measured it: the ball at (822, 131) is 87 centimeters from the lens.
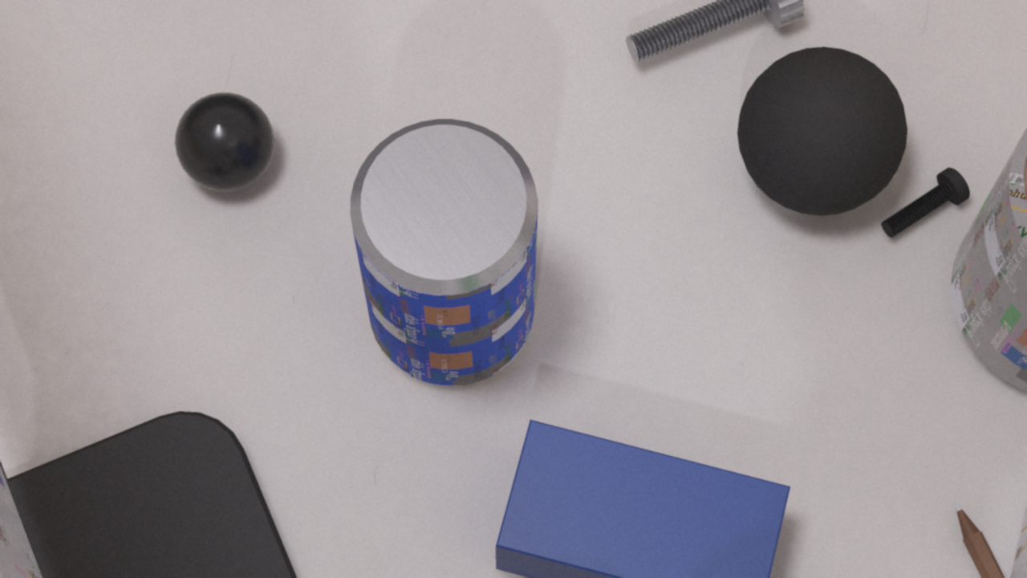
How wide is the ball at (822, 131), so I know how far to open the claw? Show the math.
Distance from the camera ≈ 87.0 cm (from the question)
Opposite edges: (743, 103), (901, 159)
Size in pixels = √((901 − 743)² + (159 − 103)²) = 168 px
Focal length ≈ 2240 px
Actual size = distance from the camera × size in pixels / focal length = 87.0 × 168 / 2240 = 6.5 cm
